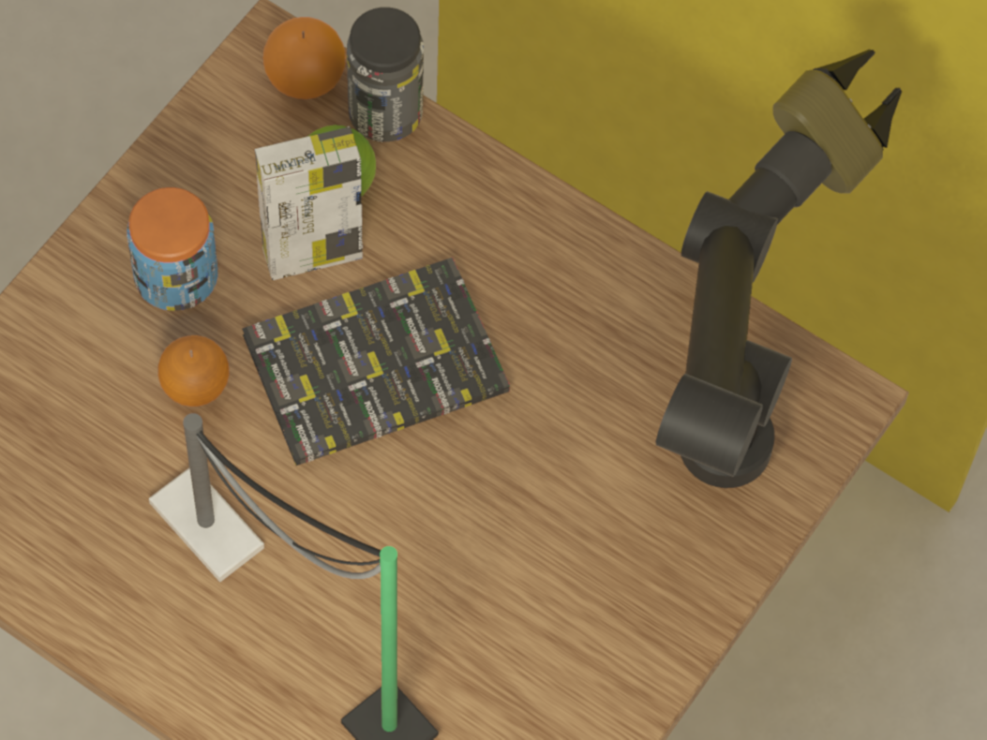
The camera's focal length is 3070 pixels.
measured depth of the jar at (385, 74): 9.6 feet
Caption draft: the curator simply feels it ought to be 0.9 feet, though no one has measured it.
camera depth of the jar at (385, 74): 9.6 feet
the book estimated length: 0.7 feet
